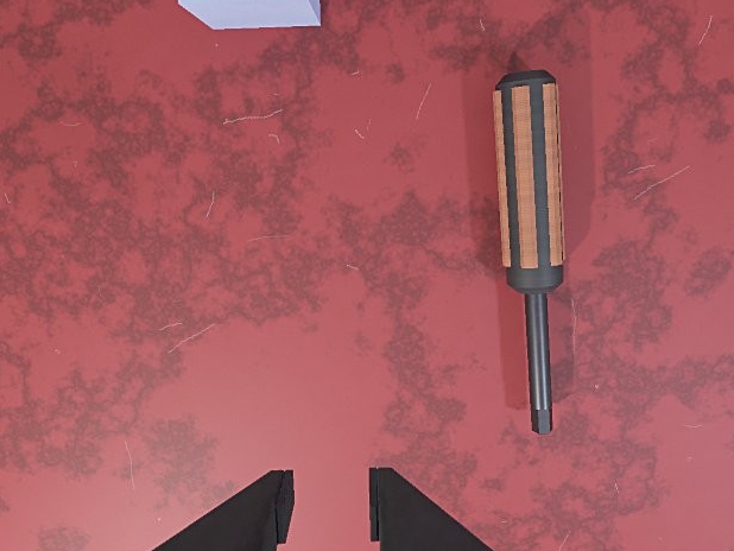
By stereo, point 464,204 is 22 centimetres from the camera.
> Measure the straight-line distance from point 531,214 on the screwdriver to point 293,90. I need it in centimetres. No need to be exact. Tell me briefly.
As the crow flies, point 531,214 on the screwdriver to point 293,90 is 9 centimetres.
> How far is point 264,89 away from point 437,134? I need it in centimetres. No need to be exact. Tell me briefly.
The Euclidean distance from point 264,89 to point 437,134 measures 6 centimetres.
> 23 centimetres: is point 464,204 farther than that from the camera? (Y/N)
N
